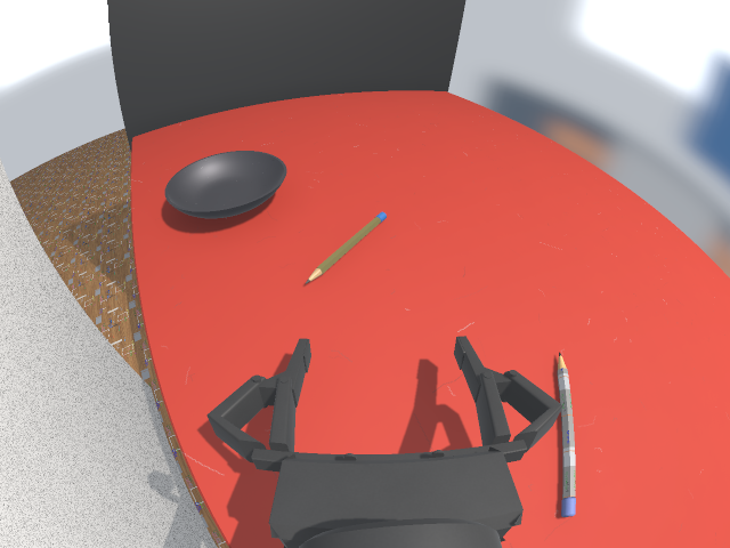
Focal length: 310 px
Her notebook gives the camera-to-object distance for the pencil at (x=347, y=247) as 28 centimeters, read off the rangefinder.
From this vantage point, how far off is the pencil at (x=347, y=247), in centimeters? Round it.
It's 28 centimeters, as stated.
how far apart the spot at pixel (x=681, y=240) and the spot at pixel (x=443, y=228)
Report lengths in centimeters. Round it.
I get 63 centimeters.
